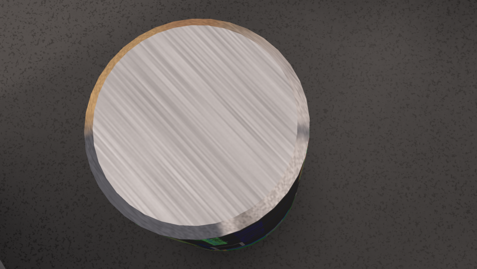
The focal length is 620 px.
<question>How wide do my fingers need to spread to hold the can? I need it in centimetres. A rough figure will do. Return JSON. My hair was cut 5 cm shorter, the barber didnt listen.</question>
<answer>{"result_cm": 7}</answer>
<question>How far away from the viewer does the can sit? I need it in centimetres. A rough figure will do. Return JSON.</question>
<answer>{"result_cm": 20}</answer>
